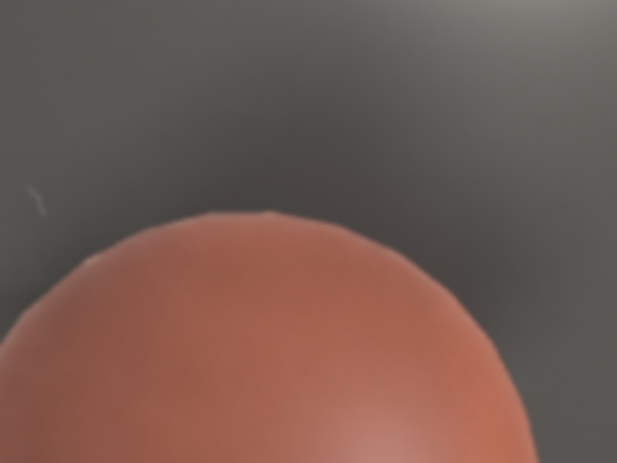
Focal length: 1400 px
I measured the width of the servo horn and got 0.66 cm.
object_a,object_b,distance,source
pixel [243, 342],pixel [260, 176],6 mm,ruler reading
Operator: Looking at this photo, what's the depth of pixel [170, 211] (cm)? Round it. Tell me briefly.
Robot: That's 19 cm.
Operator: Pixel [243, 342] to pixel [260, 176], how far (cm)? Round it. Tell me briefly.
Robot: 6 mm can't be right. It looks like about 6 cm.
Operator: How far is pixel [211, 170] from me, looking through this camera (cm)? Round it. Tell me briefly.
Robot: About 19 cm.
